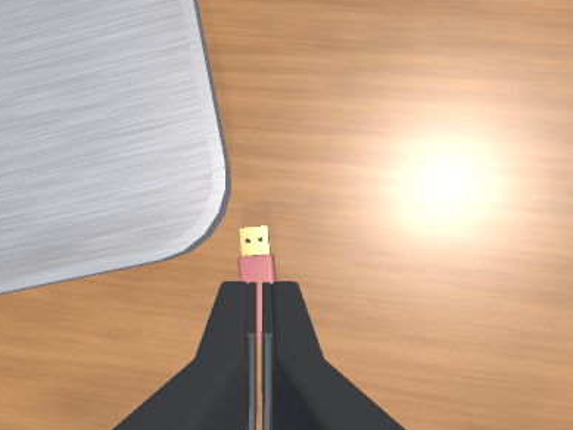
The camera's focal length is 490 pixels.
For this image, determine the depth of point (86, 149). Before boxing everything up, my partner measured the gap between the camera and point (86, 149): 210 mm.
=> 210 mm
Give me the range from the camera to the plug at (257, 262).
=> 196 mm
